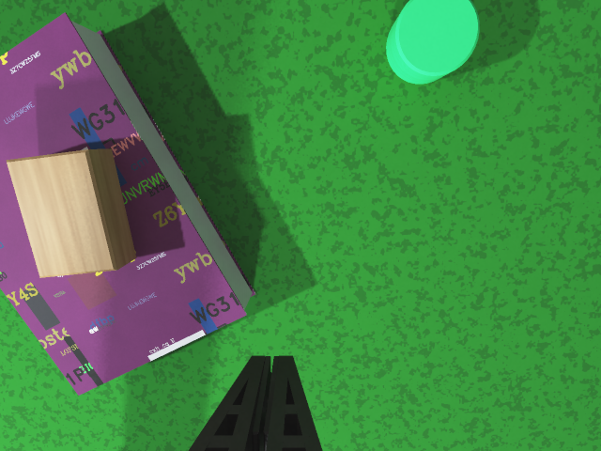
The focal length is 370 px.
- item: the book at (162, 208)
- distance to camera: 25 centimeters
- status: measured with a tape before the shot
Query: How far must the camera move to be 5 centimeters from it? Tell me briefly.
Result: Going by the figure you gave, it's 20 centimeters.
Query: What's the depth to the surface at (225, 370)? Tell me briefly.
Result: Depth: 31.9 centimeters.
